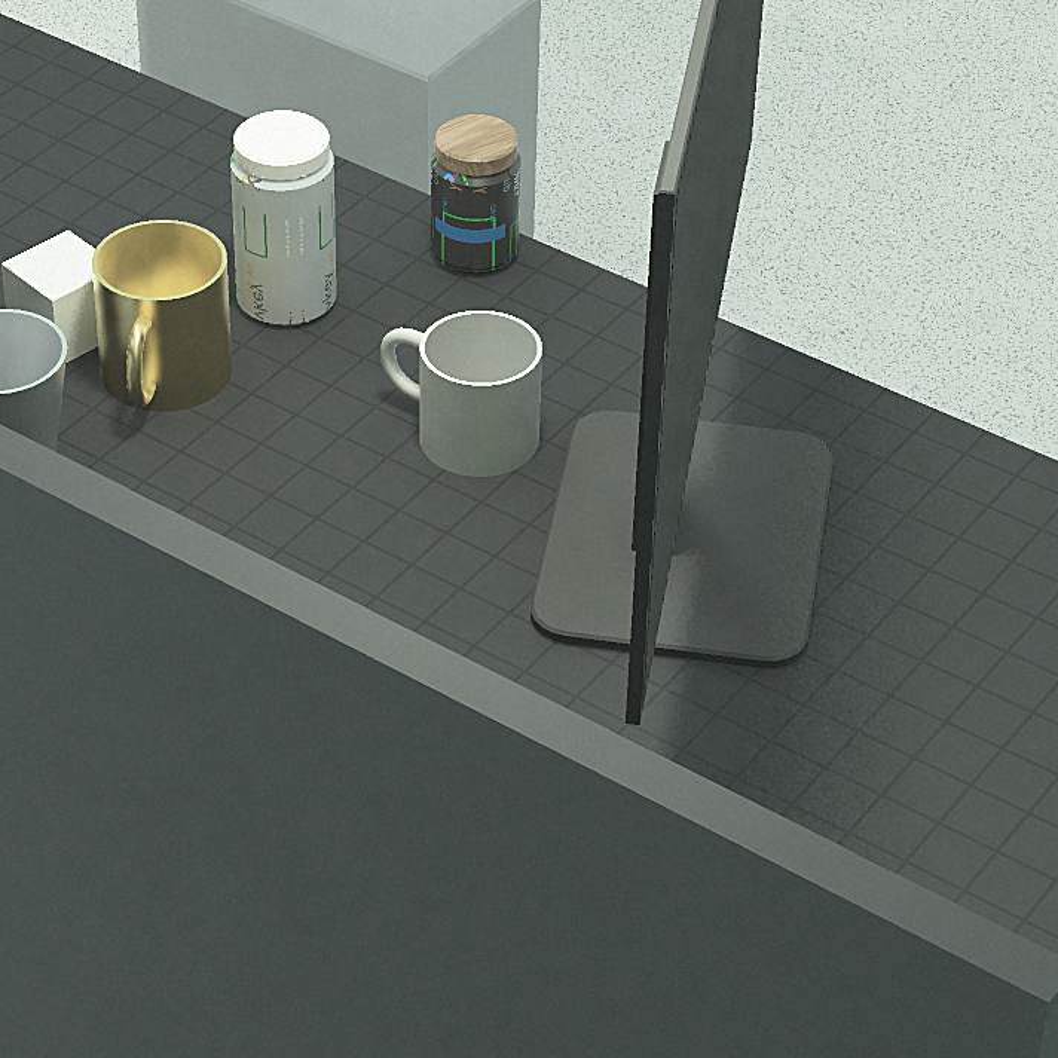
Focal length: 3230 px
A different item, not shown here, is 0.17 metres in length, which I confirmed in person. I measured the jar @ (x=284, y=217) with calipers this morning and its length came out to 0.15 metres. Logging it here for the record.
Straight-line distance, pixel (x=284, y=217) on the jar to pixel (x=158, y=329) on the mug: 0.12 metres.
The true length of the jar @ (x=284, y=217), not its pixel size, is 0.15 metres.
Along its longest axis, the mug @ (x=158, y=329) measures 0.13 metres.
